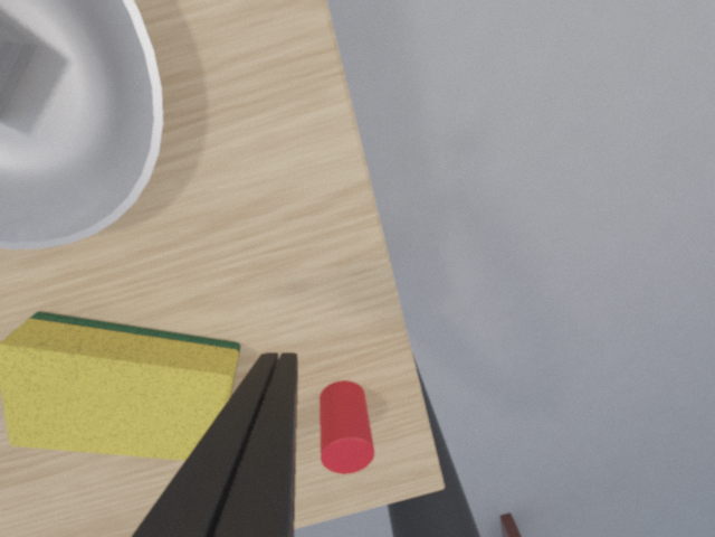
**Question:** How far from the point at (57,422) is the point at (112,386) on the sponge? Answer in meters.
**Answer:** 0.04

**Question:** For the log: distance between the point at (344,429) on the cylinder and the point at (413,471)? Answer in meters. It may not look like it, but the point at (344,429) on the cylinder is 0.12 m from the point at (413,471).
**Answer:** 0.12

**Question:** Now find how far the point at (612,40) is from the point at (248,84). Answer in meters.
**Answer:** 0.959

